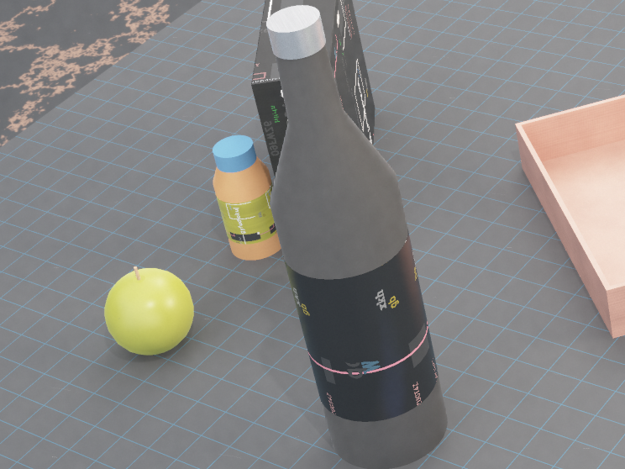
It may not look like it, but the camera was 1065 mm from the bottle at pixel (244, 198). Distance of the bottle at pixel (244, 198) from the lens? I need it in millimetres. 1065 mm.
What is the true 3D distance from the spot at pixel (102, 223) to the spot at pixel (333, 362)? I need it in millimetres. Around 327 mm.
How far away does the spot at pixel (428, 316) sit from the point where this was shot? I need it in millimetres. Around 1010 mm.
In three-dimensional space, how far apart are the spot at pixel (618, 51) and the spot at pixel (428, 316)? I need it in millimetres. Around 301 mm.
